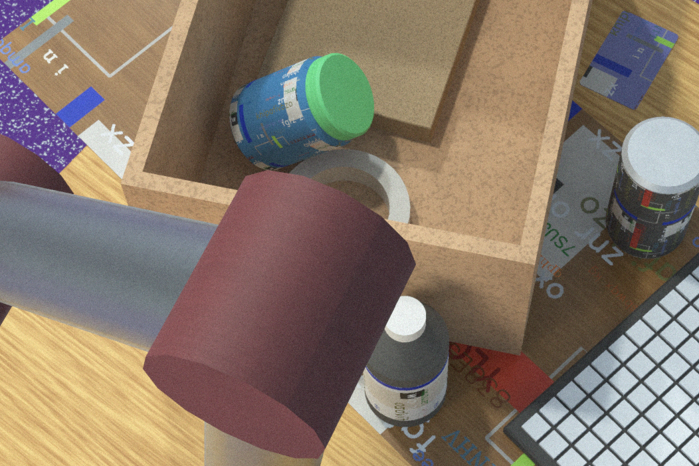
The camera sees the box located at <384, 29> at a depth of 138.6 cm.
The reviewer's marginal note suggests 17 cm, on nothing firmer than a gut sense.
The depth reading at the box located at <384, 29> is 138.6 cm.
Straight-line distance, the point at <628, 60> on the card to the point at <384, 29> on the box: 21.2 cm.
